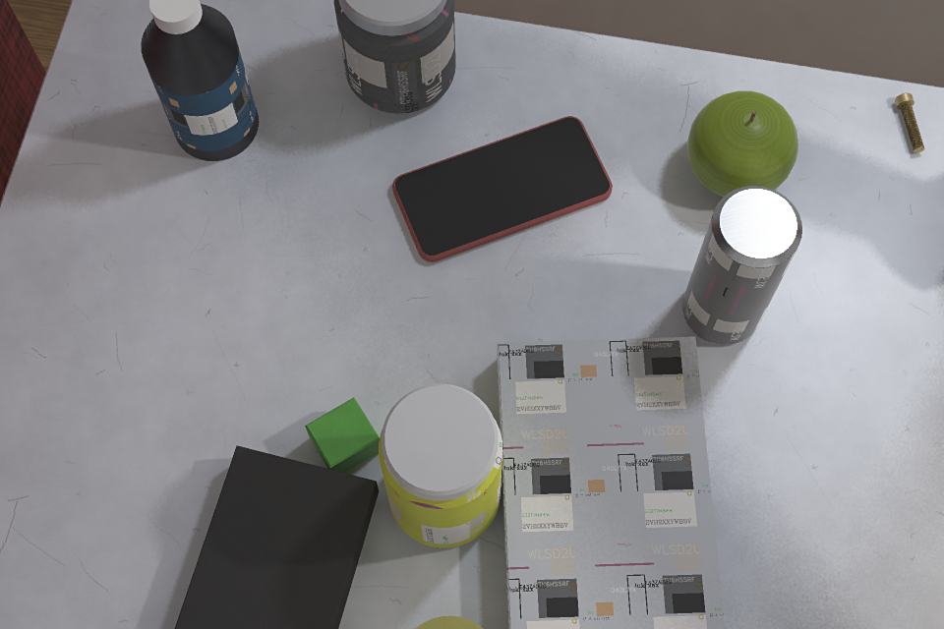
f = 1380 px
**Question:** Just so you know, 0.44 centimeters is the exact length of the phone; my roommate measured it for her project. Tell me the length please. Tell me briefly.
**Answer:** That 0.44 centimeters doesn't fit this picture. I'd estimate 14.3 centimeters.

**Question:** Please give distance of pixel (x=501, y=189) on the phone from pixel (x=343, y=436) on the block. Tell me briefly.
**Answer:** About 21.1 centimeters.

